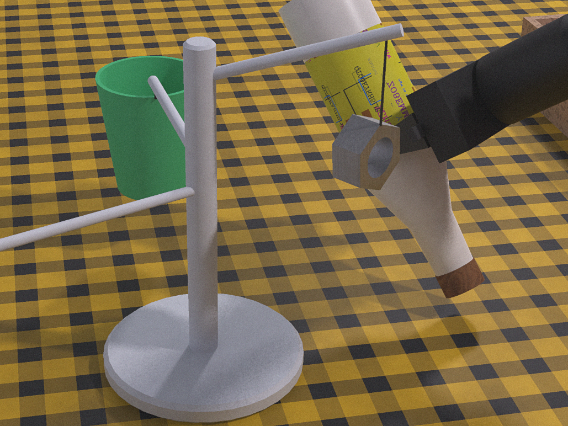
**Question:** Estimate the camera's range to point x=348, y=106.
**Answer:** 79.8 cm

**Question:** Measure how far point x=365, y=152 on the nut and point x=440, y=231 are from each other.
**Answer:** 16 cm

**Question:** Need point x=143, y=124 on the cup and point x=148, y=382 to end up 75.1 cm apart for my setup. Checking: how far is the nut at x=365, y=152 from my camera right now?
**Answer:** 67 cm

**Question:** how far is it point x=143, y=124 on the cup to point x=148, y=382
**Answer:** 18.8 cm

